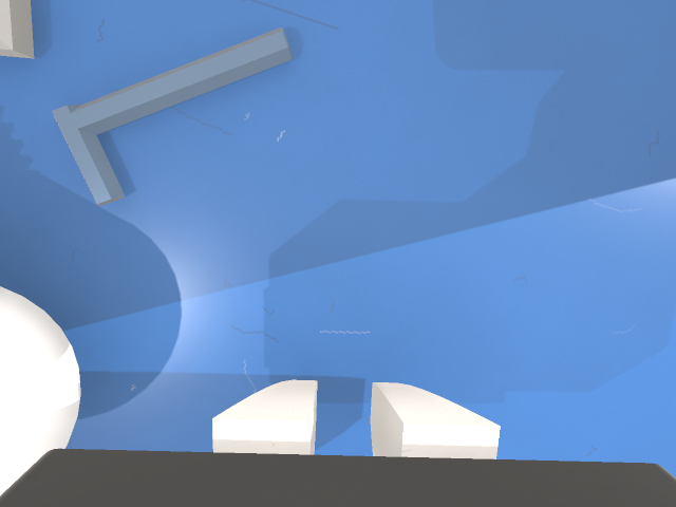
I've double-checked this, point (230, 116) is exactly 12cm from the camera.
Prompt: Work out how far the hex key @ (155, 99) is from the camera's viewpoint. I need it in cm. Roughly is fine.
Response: Approx. 11cm

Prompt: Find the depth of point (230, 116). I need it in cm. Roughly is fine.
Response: 12cm

